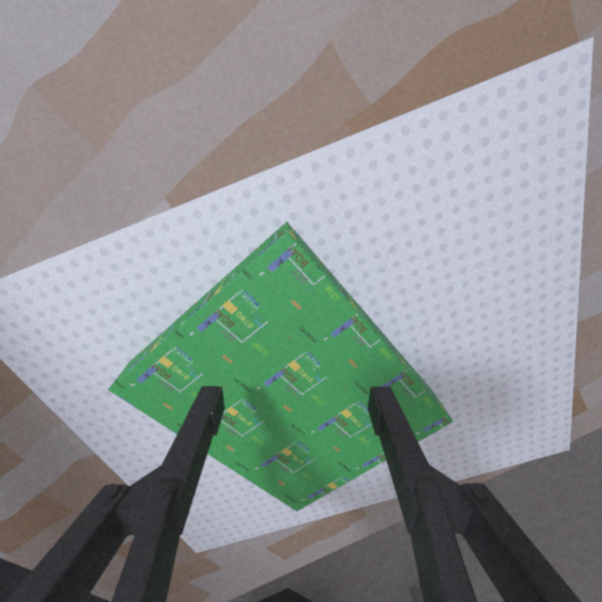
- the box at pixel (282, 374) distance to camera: 0.17 m.
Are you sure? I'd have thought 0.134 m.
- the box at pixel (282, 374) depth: 0.17 m.
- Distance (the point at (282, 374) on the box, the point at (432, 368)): 0.113 m.
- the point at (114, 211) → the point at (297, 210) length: 0.097 m.
